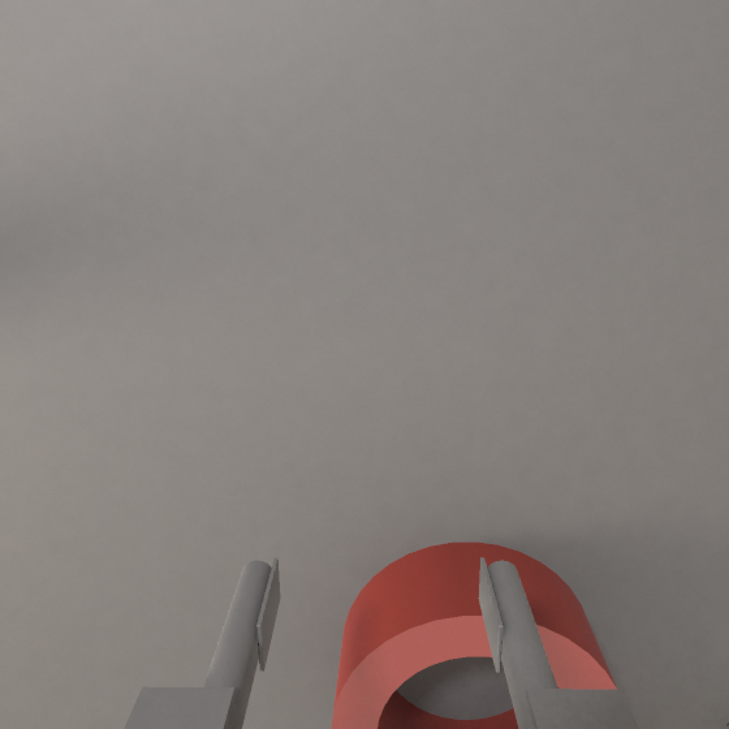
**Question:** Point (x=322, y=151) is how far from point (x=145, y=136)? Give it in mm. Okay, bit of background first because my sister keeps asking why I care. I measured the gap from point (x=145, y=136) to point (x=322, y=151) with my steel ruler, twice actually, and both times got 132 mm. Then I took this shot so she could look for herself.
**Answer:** 132 millimeters

